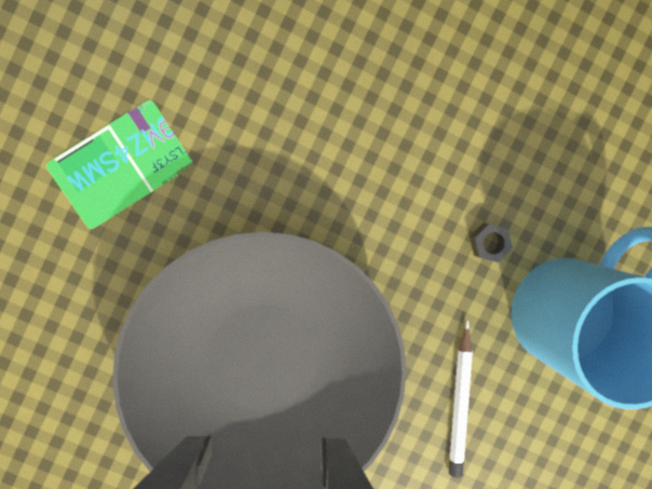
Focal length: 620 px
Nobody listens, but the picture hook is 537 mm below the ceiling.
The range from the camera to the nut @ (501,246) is 458 mm.
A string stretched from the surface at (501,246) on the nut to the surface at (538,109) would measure 105 mm.
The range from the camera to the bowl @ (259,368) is 455 mm.
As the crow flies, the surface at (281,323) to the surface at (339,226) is 82 mm.
